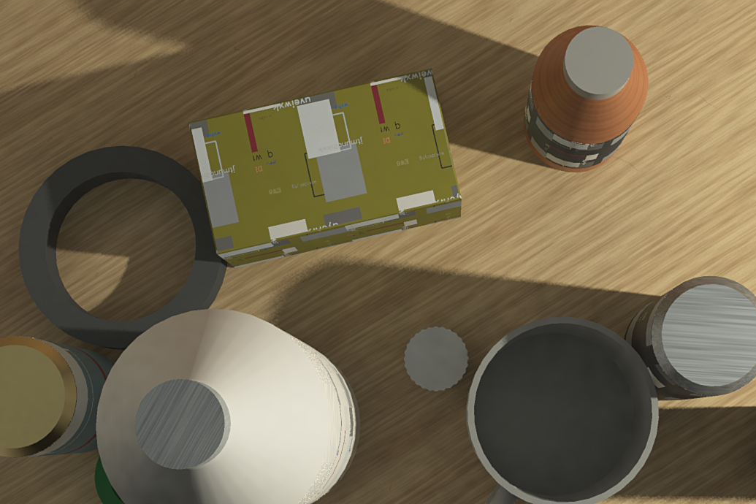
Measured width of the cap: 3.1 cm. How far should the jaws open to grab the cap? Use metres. 0.031 meters.
